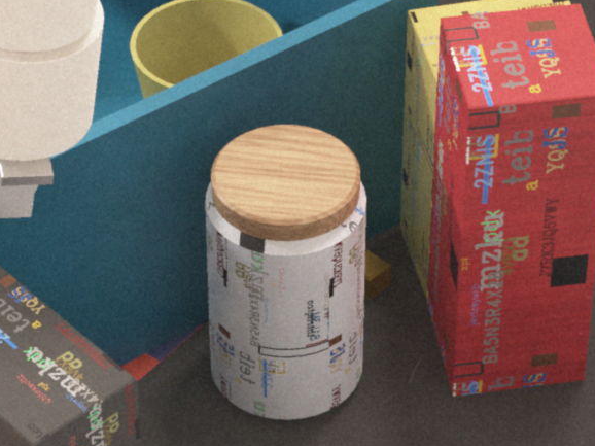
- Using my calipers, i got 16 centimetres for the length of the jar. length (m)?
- 0.16 meters.
